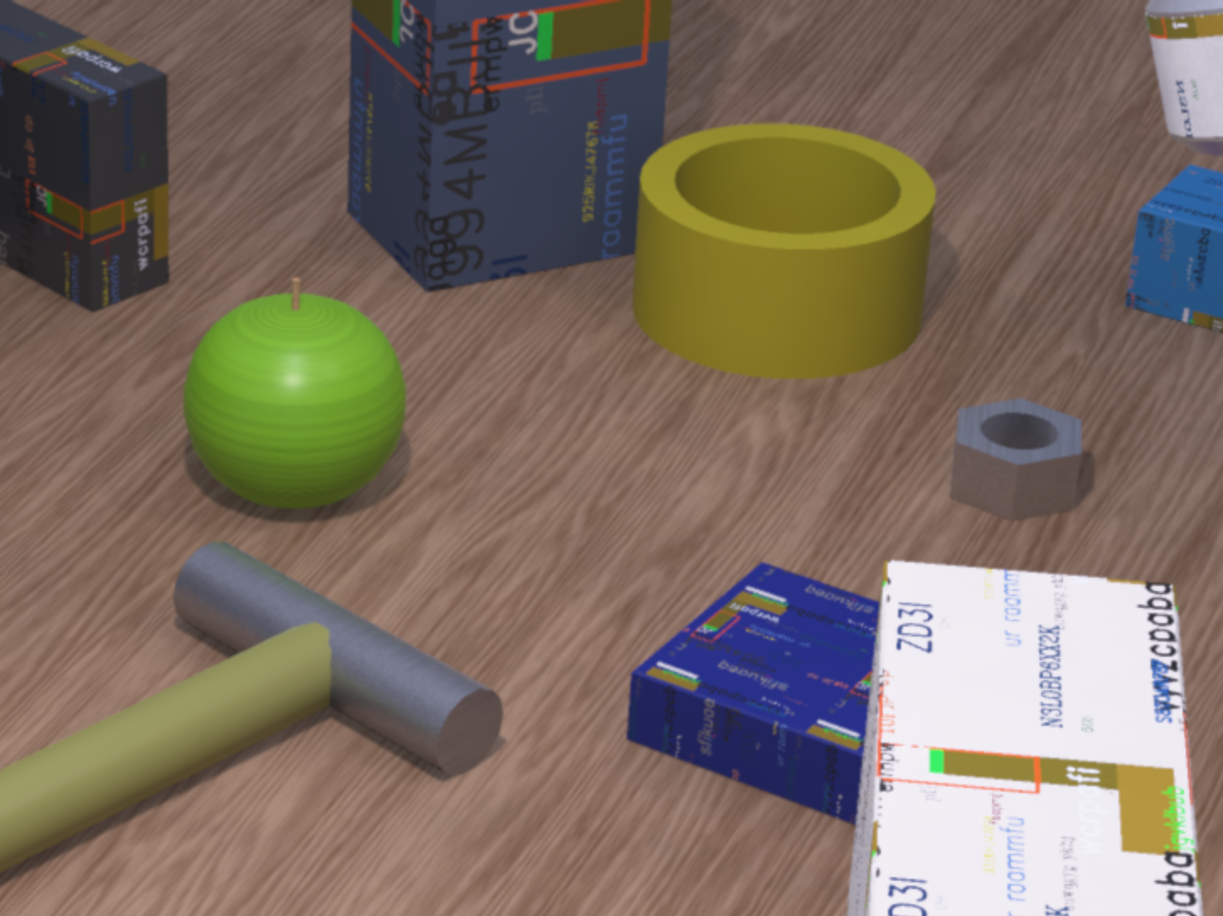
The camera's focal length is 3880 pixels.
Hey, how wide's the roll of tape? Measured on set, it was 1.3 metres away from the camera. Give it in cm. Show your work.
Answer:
Distance from the camera ≈ 130.0 cm (as stated)
Edges: (637, 240), (927, 262)
Size in the image = √((927 − 637)² + (262 − 240)²) = 291 px
Actual size = distance from the camera × size in the image / focal length = 130.0 × 291 / 3880 = 9.8 cm
